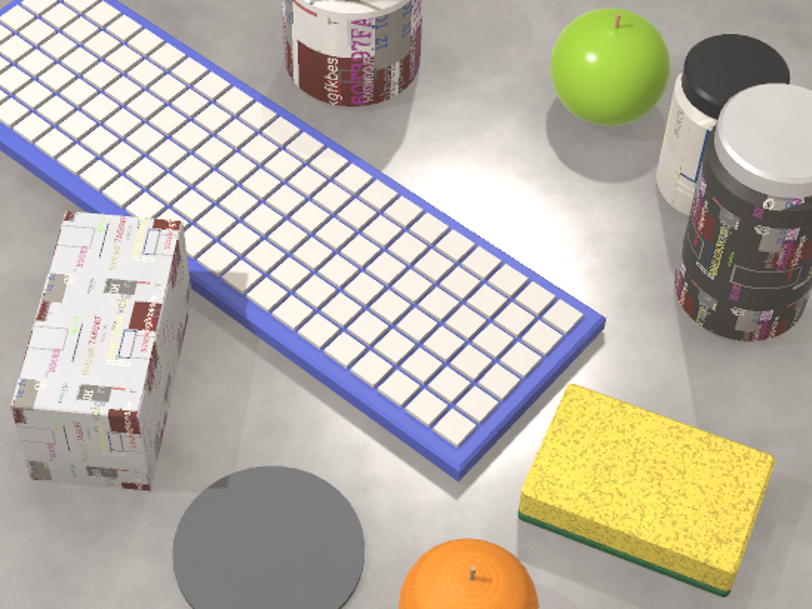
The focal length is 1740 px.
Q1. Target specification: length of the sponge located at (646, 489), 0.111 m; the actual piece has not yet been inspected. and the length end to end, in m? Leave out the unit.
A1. 0.112

